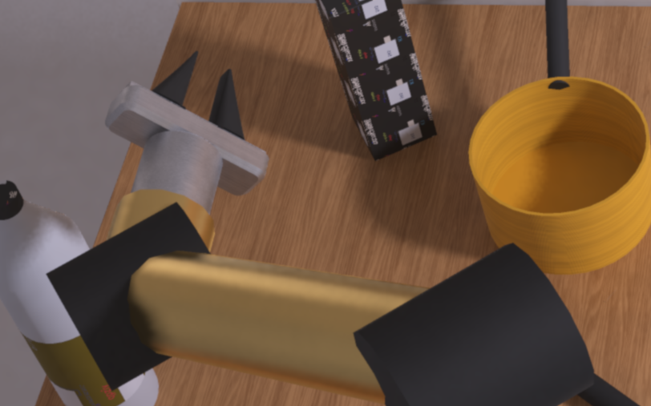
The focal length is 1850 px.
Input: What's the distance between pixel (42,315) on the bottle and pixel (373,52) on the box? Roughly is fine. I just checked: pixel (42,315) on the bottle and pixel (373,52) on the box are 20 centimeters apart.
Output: 20 centimeters
